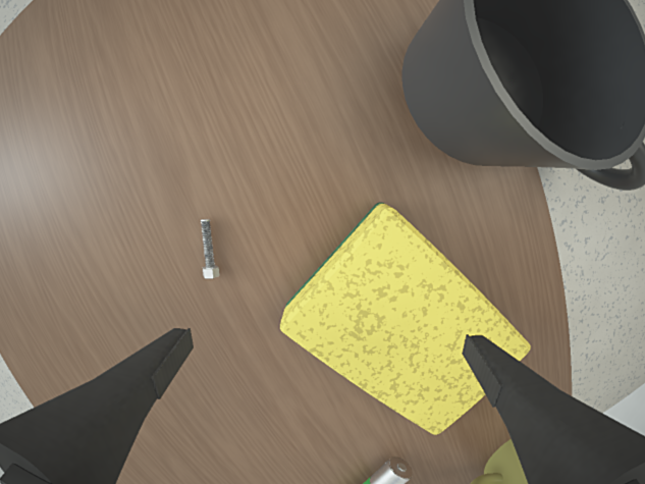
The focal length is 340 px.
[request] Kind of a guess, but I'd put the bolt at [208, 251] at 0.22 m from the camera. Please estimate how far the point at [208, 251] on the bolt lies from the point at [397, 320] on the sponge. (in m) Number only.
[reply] 0.097
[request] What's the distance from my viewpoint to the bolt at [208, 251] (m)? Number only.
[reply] 0.161
